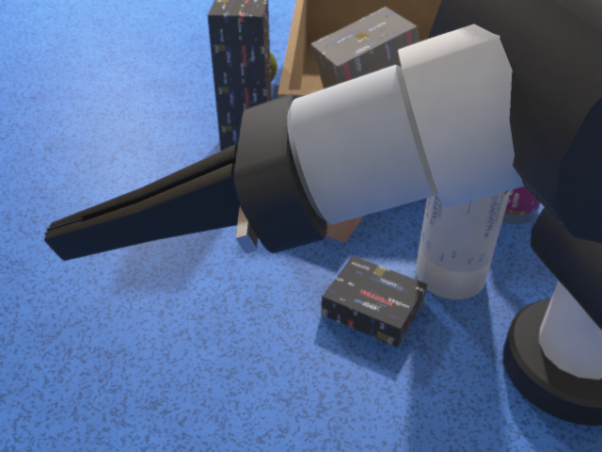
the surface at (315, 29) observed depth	1.11m
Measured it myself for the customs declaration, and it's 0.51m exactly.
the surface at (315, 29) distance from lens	0.51m
